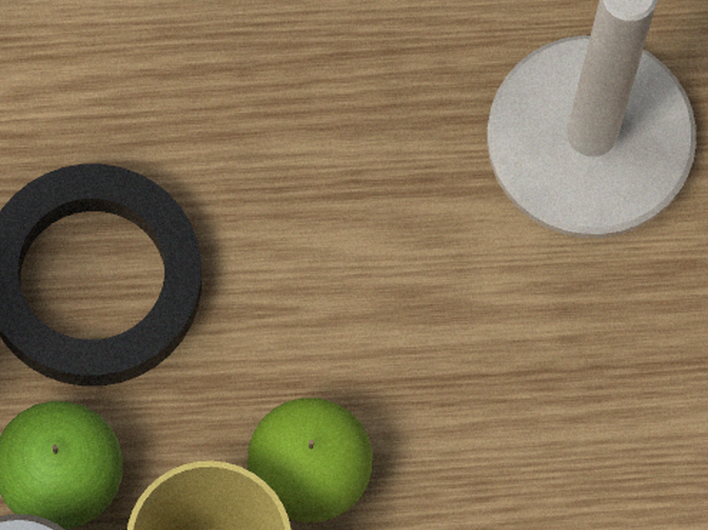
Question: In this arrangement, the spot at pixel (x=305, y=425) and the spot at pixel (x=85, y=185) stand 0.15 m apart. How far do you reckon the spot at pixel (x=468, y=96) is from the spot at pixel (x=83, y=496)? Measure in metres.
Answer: 0.26

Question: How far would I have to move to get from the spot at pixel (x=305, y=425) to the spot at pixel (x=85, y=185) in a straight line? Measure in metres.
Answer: 0.15

